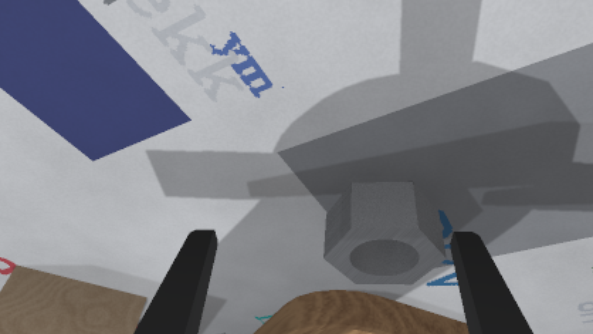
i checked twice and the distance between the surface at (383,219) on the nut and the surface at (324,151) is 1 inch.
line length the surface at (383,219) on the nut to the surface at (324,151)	1 inch.
